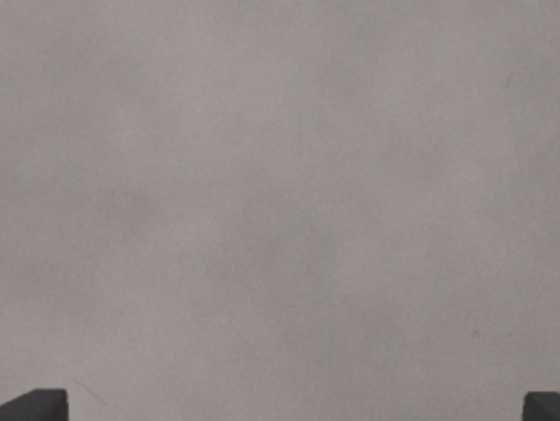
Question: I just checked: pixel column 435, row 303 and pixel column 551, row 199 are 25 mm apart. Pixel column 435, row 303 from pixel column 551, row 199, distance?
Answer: 25 mm

